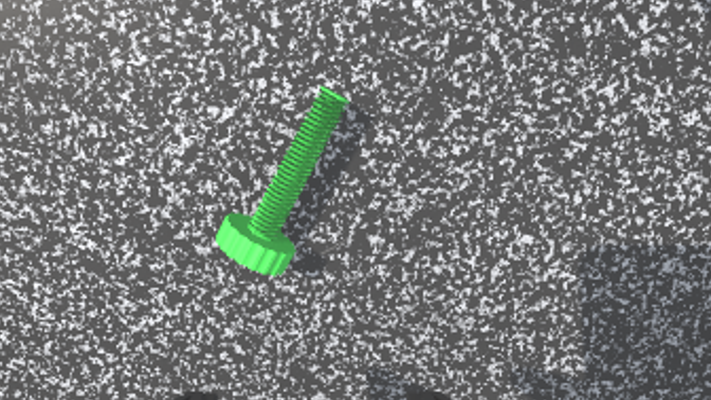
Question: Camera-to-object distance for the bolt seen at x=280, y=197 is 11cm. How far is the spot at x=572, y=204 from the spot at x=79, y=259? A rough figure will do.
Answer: 10cm

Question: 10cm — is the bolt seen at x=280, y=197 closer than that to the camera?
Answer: No

